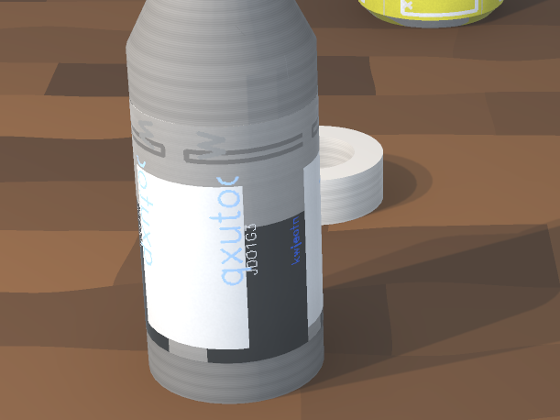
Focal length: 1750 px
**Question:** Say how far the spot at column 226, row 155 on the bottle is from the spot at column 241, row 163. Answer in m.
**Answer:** 0.005 metres

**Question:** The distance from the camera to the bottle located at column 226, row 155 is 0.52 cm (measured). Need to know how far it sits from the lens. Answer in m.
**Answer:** That 0.52 cm doesn't fit this picture. I'd estimate 0.523 metres.

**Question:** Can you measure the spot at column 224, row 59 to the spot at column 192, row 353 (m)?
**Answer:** 0.1 metres

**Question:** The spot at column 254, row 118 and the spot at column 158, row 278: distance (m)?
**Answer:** 0.066 metres

